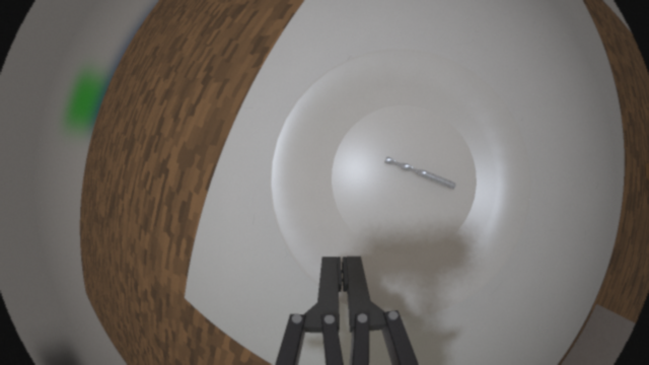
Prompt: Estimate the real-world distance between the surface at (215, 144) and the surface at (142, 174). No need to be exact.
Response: 37 in.

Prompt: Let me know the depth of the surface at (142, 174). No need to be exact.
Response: 52 in.

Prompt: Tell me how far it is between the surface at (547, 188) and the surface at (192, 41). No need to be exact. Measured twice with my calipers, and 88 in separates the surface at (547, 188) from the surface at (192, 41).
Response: 88 in.

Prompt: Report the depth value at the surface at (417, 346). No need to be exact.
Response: 6 in.

